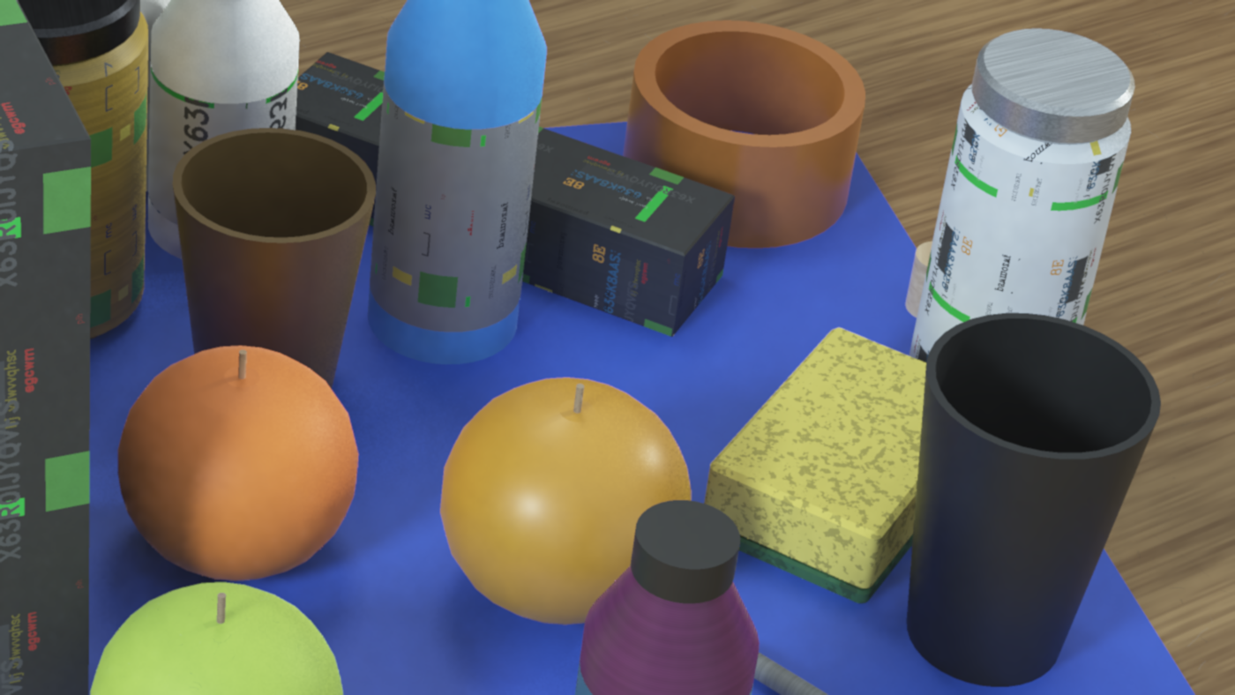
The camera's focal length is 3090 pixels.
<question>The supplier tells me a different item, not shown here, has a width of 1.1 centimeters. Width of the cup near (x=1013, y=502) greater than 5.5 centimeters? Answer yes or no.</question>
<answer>yes</answer>
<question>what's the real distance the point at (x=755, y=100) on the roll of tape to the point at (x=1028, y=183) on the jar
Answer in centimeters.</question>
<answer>22.8</answer>
